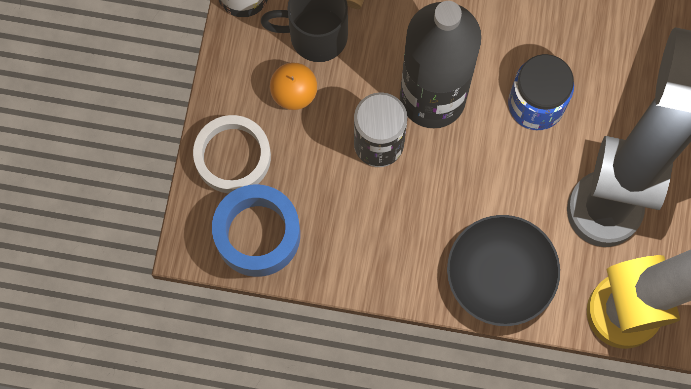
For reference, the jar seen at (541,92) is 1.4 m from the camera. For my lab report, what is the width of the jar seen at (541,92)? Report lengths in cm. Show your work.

Distance = 140.0 cm (as stated)
Edge pixels: (515, 79), (567, 105)
Size in the image = √((567 - 515)² + (105 - 79)²) = 58 px
Focal length ≈ 1490 px
Actual size = distance × size in the image / focal length = 140.0 × 58 / 1490 = 5.4 cm
